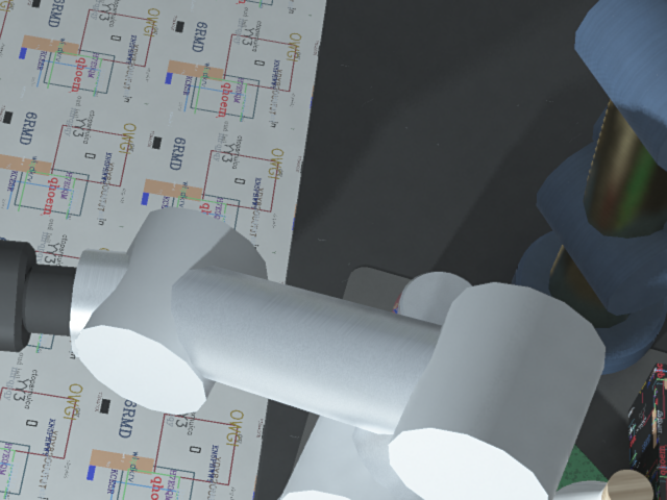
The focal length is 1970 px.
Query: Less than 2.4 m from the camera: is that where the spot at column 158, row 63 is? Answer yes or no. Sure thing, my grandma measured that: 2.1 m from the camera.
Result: yes
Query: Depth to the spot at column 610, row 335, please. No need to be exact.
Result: Depth: 1.3 m.
